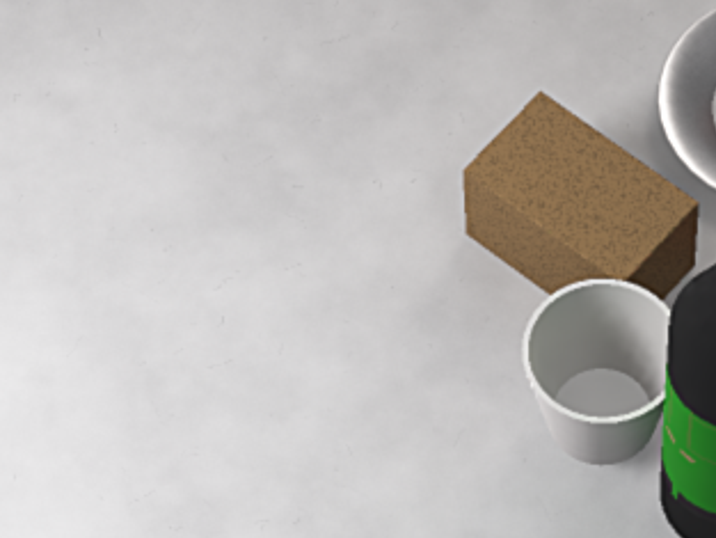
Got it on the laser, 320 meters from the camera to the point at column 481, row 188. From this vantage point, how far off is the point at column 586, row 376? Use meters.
1.86 meters
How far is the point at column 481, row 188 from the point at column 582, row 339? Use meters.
0.1 meters
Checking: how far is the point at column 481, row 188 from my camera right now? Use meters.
About 1.85 meters, going by the photo. Is 320 meters a typo?
